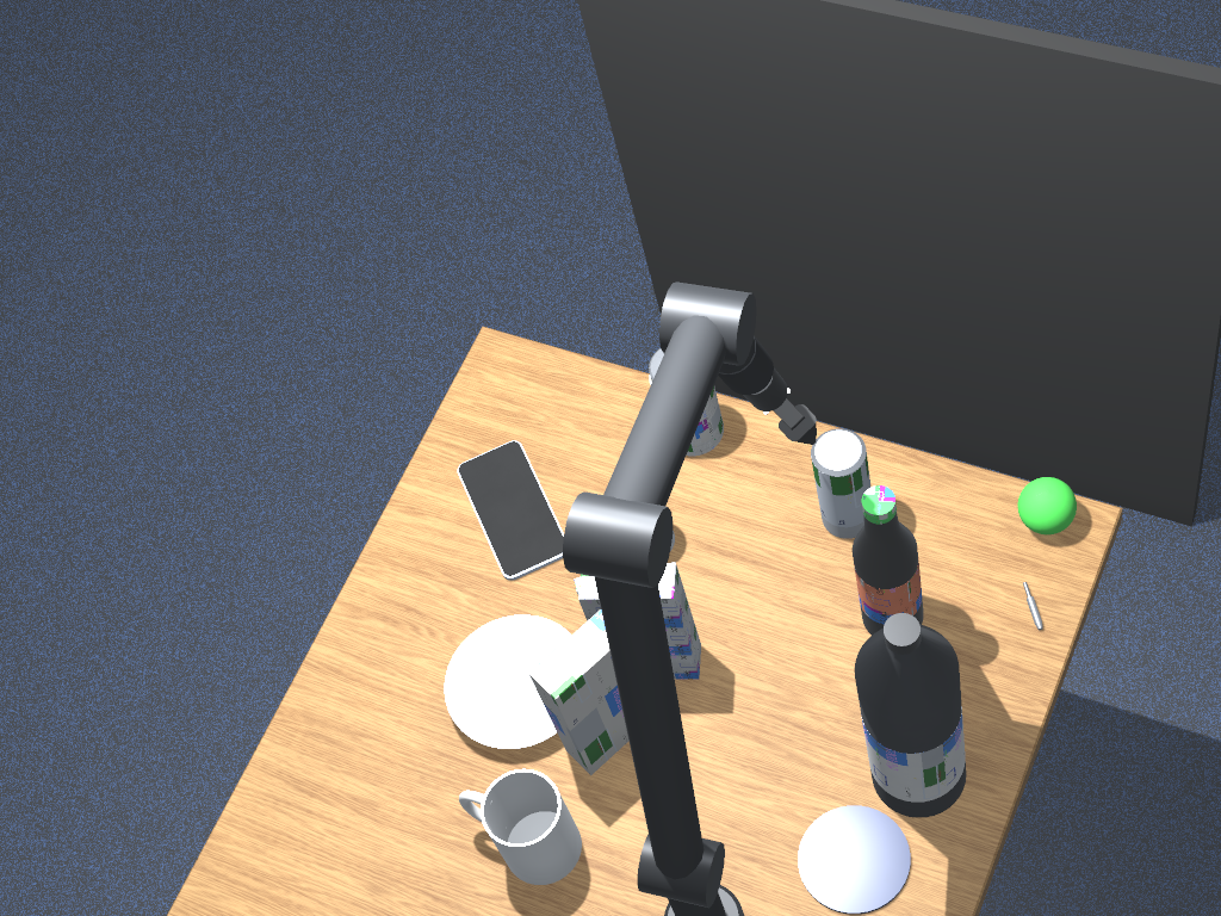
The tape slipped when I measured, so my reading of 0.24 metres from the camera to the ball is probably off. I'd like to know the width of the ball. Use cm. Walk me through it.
Distance from the camera: about 204.0 cm
Edge pixels: (1018, 505), (1076, 505)
Size in pixels = 1076 - 1018 = 58 px
Focal length: about 2100 px
Real size = distance from the camera * size in pixels / focal length = 204.0 * 58 / 2100 = 5.6 cm
